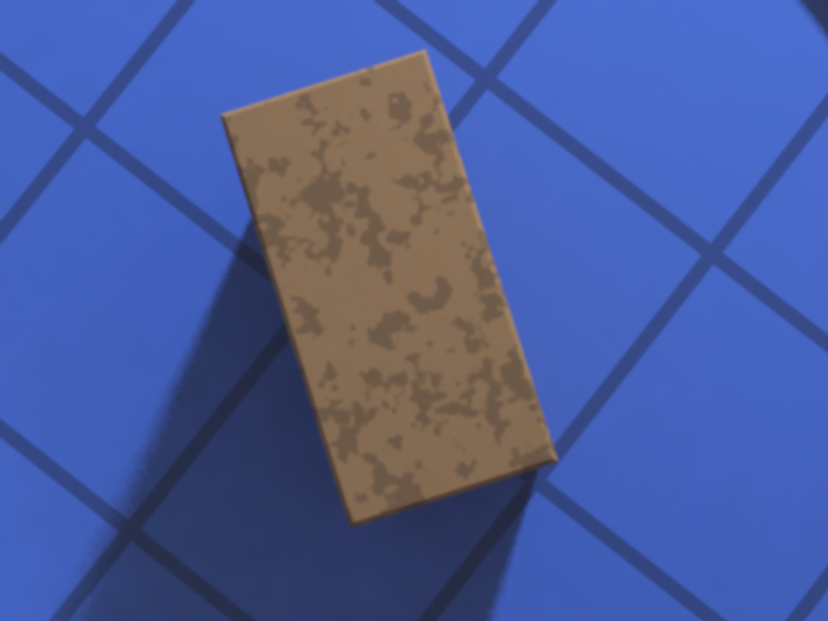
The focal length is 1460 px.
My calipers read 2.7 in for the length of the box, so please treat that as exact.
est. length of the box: 2.7 in
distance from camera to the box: 9.1 in
